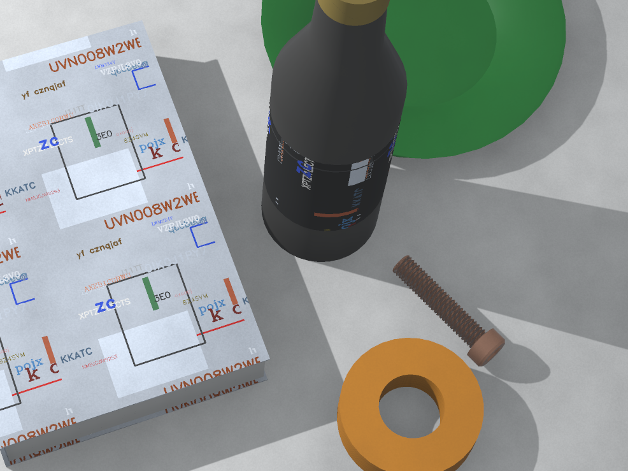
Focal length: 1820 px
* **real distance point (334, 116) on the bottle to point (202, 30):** 20.6 centimeters.
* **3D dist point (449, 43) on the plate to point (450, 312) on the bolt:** 15.7 centimeters.
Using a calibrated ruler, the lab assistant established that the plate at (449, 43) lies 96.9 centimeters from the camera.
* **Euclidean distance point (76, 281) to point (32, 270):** 2.1 centimeters.
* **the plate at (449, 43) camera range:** 96.9 centimeters.
